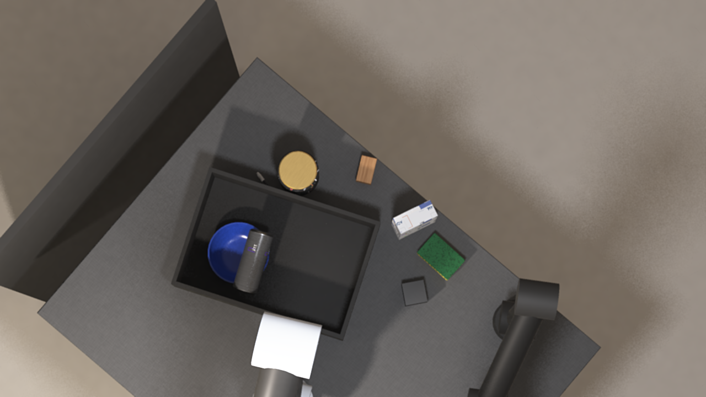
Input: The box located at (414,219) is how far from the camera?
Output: Approx. 16.8 feet.
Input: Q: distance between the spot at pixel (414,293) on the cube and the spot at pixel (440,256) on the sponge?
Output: Approx. 0.3 feet.
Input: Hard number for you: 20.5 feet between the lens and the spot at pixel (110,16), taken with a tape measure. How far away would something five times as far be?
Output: 102.5 feet.
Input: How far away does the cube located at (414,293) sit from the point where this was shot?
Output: Approx. 17.2 feet.
